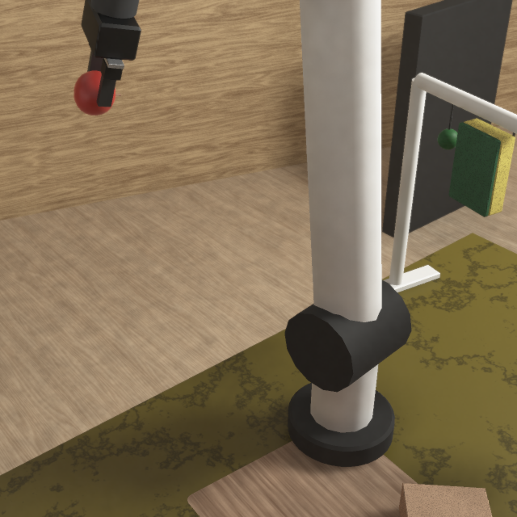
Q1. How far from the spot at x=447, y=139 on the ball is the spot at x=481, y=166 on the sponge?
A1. I get 3.4 inches.

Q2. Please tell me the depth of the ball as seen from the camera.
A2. About 44.8 inches from the camera.

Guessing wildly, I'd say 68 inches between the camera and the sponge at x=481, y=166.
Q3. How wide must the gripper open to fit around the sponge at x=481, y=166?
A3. The sponge at x=481, y=166: about 2.9 inches.

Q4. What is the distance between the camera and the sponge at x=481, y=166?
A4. Around 42 inches.

